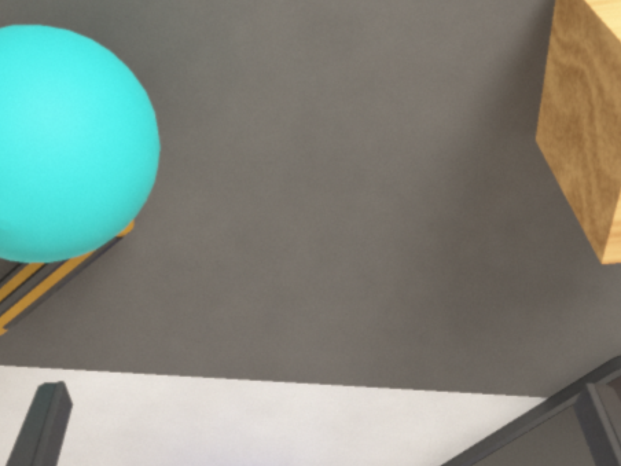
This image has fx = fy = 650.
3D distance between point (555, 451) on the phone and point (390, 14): 228 mm.
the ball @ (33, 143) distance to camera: 127 mm.
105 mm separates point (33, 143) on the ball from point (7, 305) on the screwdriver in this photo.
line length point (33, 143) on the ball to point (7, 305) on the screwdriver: 105 mm.
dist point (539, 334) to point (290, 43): 157 mm.
